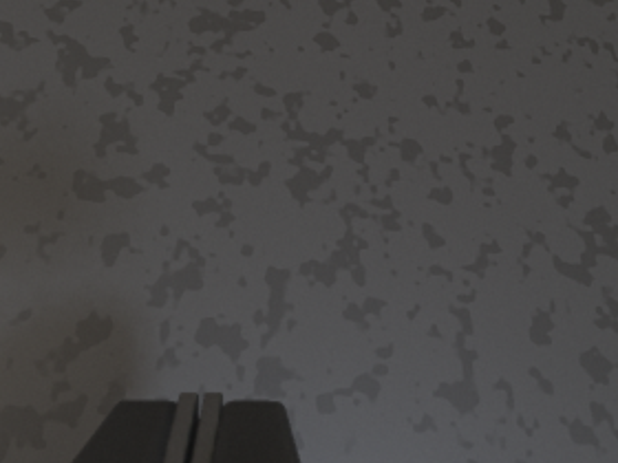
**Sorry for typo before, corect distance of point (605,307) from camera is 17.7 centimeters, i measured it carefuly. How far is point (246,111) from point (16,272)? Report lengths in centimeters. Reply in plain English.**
It comes to 6.5 centimeters.

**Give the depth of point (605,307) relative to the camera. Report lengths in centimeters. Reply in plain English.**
That's given as 17.7 centimeters.

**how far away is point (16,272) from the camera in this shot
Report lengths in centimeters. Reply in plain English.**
That's 15.2 centimeters.

